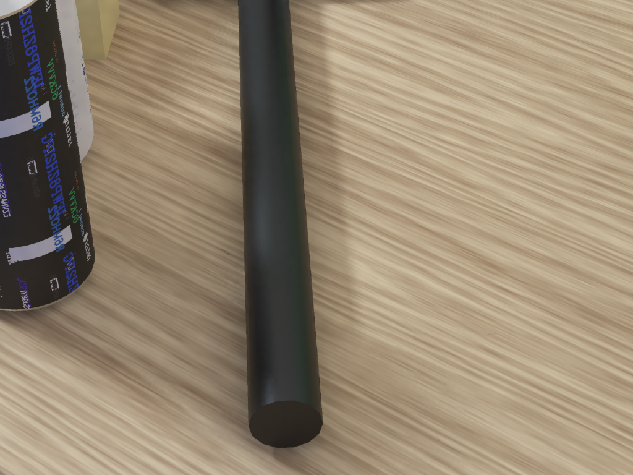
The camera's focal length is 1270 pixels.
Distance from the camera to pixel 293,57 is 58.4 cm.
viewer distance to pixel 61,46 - 43.1 cm.
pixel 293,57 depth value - 58.4 cm.
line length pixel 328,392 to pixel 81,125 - 16.6 cm.
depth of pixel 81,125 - 53.3 cm.
